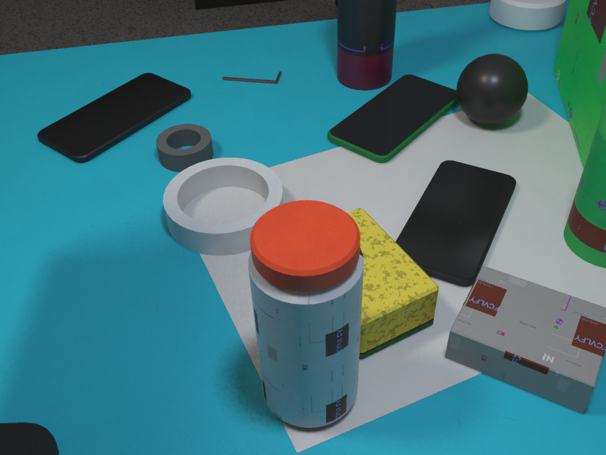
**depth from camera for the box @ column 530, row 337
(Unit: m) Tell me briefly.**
0.429 m or so.

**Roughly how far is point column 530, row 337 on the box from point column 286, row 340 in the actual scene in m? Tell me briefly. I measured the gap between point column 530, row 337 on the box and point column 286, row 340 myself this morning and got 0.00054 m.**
0.00054 m can't be right. It looks like about 0.171 m.

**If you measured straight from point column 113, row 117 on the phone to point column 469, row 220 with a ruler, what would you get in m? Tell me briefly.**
About 0.367 m.

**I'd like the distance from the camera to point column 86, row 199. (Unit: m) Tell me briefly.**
Approximately 0.593 m.

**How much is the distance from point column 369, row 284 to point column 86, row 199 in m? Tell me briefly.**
I get 0.282 m.

